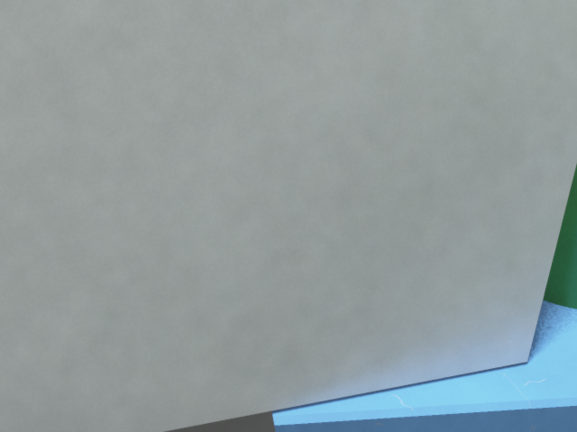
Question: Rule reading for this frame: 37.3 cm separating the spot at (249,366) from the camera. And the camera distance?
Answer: 37.3 cm

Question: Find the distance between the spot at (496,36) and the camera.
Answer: 37.8 cm

